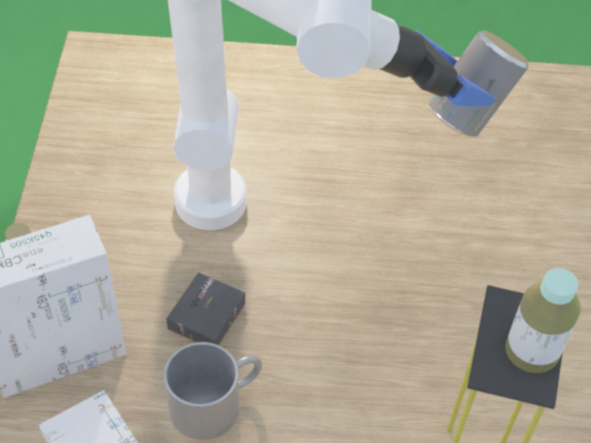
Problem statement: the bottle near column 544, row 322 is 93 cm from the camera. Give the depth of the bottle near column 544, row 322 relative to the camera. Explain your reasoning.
Distance from the camera ≈ 93.0 cm (from the question)
So the depth is 93.0 cm.
